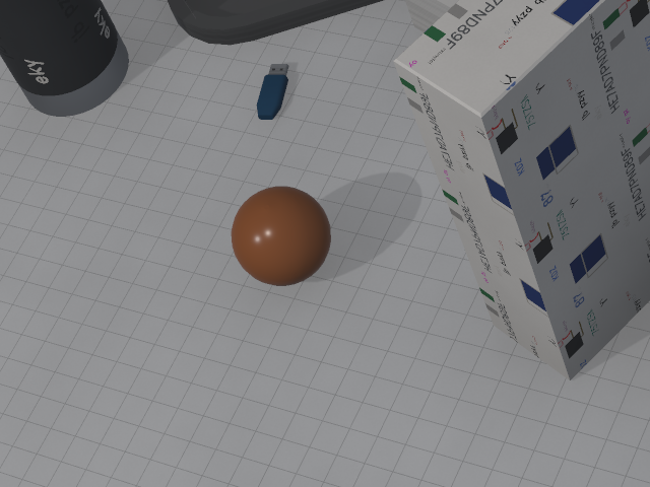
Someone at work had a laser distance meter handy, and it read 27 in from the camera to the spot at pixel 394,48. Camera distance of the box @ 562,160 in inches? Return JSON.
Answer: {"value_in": 20.9}
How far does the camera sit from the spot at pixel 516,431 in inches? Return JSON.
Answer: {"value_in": 23.2}
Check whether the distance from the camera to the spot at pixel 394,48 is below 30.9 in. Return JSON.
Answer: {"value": true}
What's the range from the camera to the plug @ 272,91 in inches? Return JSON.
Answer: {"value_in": 26.9}
